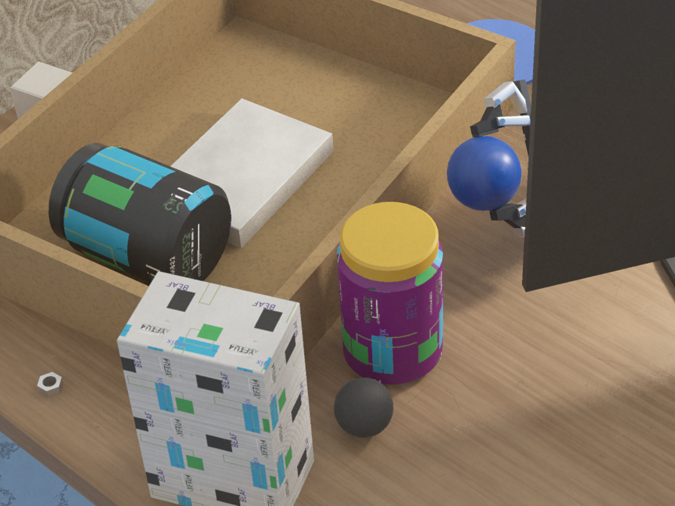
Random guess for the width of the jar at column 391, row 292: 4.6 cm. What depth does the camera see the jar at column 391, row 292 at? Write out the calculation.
Physical span ≈ 7.3 cm
Opposite edges: (339, 293), (442, 293)
Span in pixels = 442 - 339 = 103 px
Focal length ≈ 1570 px
Depth = focal length * physical span / span in pixels = 1570 * 7.3 / 103 = 111.3 cm
